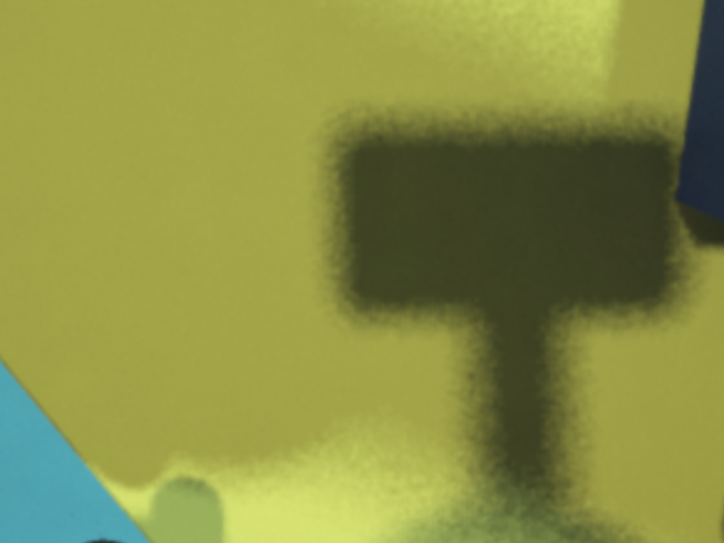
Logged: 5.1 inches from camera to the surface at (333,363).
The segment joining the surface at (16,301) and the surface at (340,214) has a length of 2 inches.
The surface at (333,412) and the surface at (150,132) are 1.9 inches apart.
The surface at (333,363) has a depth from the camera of 5.1 inches.
